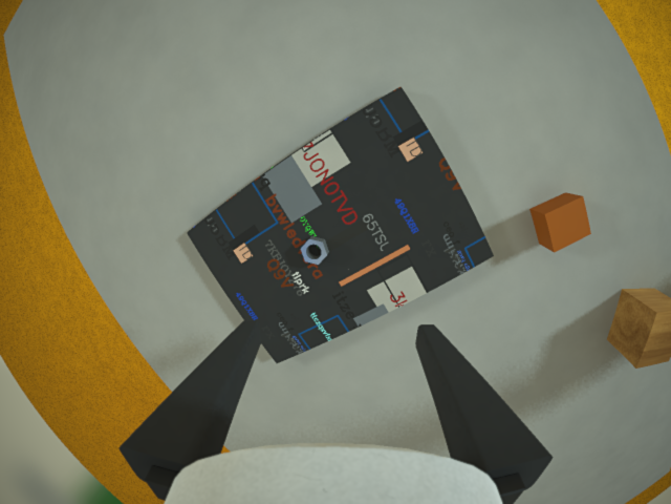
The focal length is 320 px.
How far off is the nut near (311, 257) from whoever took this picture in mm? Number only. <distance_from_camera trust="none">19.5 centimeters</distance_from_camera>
215
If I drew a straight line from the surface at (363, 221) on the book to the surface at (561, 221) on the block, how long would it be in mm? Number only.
138
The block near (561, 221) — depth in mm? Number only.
174
